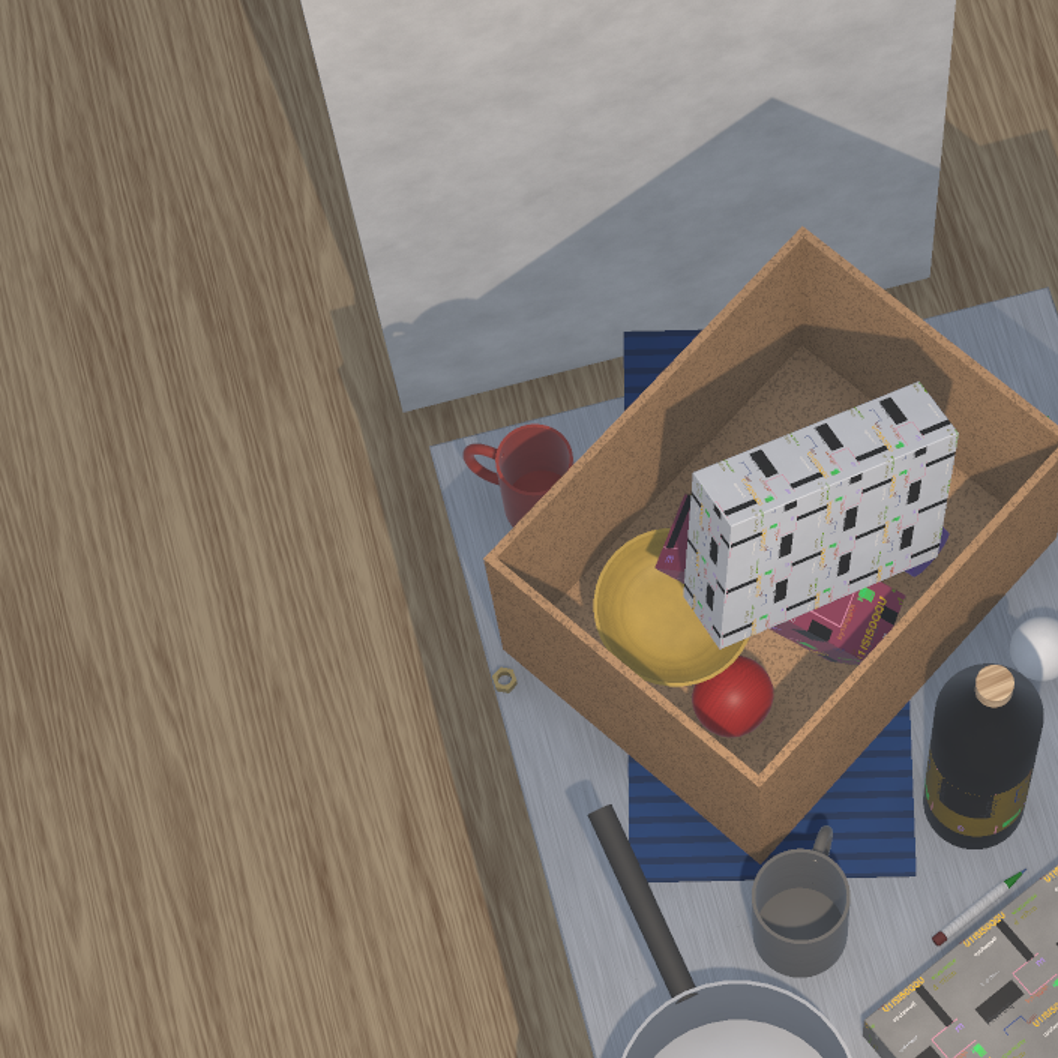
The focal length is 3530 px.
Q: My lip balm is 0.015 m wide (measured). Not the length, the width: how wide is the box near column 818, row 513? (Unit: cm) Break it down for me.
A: Distance from the camera ≈ 285.2 cm
Endpoints: (686, 569), (953, 456)
Span in the image = sqrt((953 - 686)^2 + (569 - 456)^2) = 290 px
Actual span = distance from the camera * span in the image / focal length = 285.2 * 290 / 3530 = 23.4 cm
